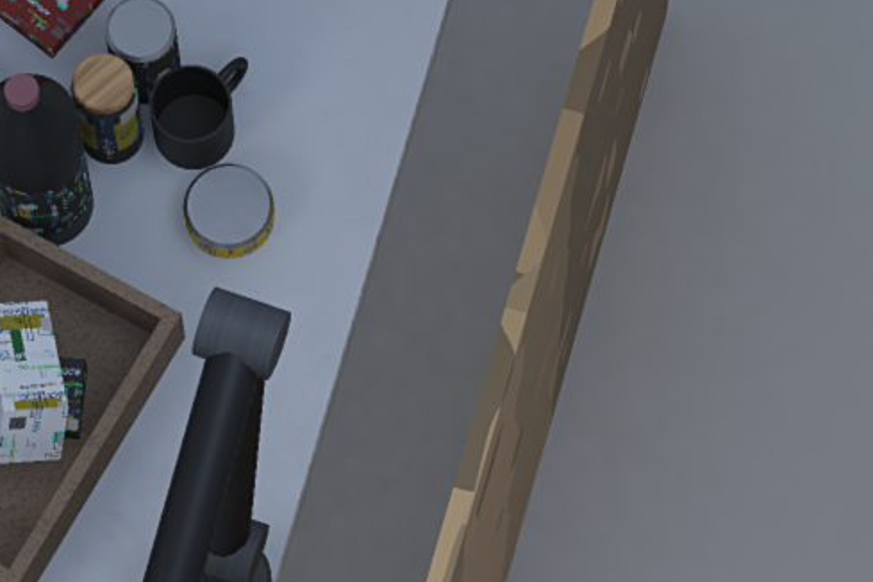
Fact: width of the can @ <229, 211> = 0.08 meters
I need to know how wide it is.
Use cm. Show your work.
Actual span ~ 8.0 cm (your figure)
So the width is 8.0 cm.
